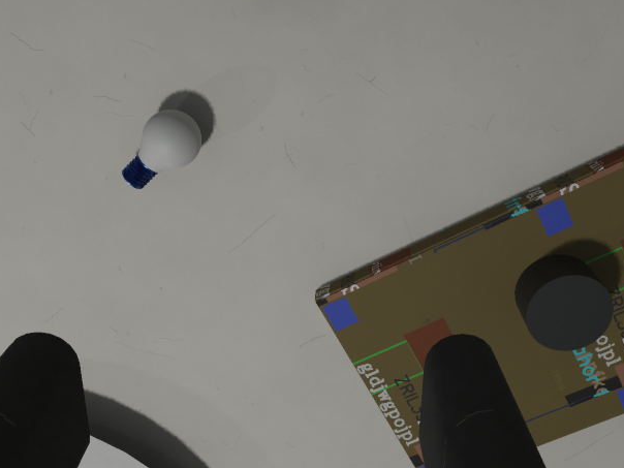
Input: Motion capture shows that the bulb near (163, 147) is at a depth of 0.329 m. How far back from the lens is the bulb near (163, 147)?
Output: 0.329 m
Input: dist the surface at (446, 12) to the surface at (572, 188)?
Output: 0.111 m
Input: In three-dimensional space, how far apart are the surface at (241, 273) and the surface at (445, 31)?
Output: 0.174 m
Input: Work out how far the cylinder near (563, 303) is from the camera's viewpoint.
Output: 0.338 m
